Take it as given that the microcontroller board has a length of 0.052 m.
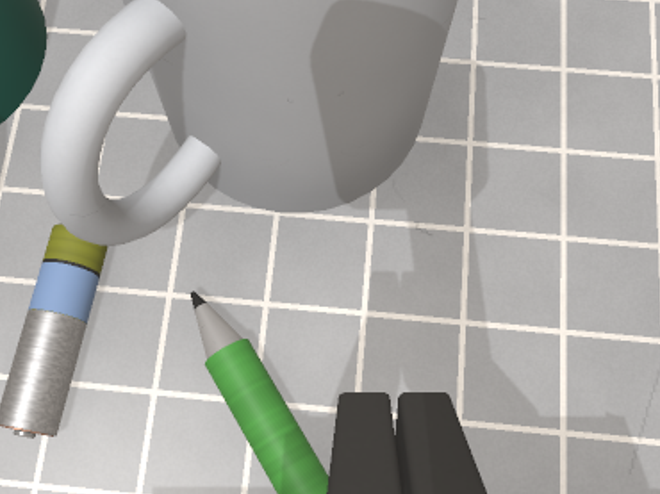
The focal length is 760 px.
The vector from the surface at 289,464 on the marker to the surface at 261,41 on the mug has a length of 0.093 m.
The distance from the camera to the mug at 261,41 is 0.126 m.
